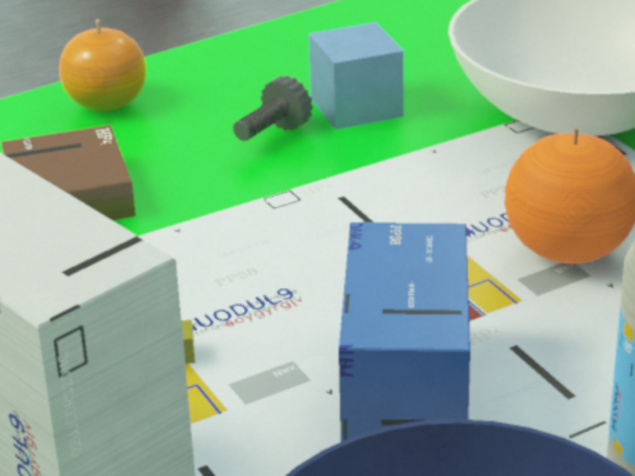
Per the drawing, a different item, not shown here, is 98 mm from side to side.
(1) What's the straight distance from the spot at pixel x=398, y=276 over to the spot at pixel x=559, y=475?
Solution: Going straight from the spot at pixel x=398, y=276 to the spot at pixel x=559, y=475 covers 148 mm.
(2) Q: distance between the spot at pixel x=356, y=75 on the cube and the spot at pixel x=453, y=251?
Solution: A string stretched from the spot at pixel x=356, y=75 on the cube to the spot at pixel x=453, y=251 would measure 290 mm.
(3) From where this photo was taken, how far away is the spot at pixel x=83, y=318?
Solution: The camera is separated from the spot at pixel x=83, y=318 by 526 mm.
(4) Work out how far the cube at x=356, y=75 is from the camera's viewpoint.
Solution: The depth of the cube at x=356, y=75 is 1084 mm.
